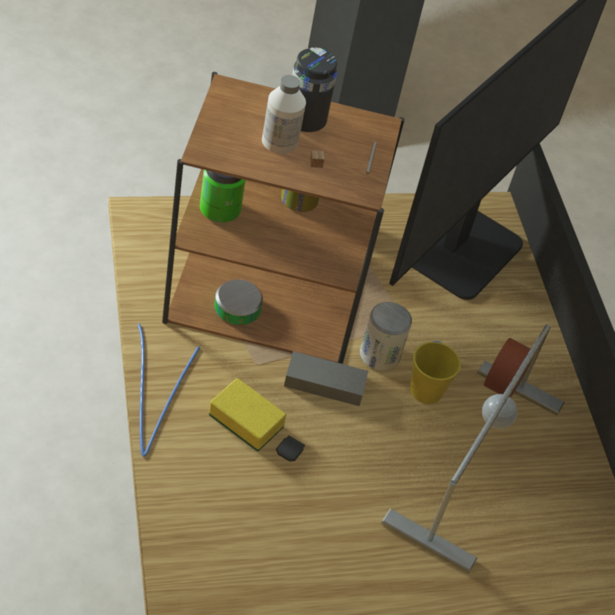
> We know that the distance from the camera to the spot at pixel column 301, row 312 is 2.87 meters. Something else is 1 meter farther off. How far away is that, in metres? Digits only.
3.87
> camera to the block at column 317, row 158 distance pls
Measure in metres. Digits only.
2.47
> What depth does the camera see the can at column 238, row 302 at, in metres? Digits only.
2.81
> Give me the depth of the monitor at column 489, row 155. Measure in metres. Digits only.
2.79
